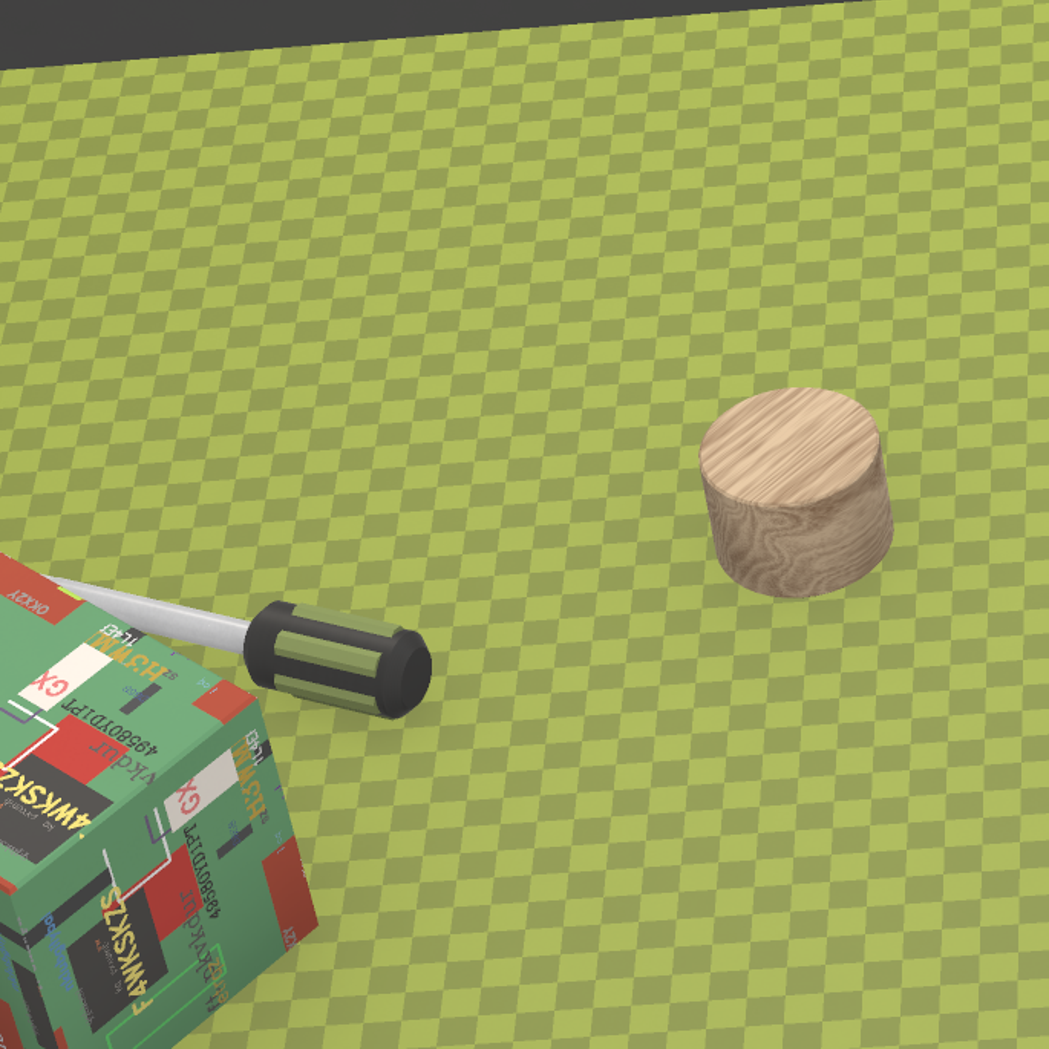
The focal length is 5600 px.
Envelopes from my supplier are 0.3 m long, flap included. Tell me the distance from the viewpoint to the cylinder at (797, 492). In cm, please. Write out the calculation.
Real size ≈ 4.1 cm
Opposite edges: (708, 507), (886, 477)
Size in pixels = √((886 − 708)² + (507 − 477)²) = 181 px
Distance = focal length × real size ÷ size in pixels = 5600 × 4.1 ÷ 181 = 126.9 cm
